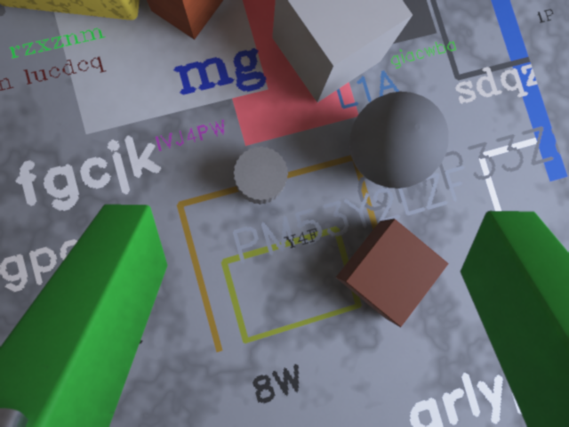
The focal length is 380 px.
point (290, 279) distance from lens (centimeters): 17
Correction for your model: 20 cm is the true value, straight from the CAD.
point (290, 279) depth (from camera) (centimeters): 20
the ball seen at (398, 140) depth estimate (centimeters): 16.4
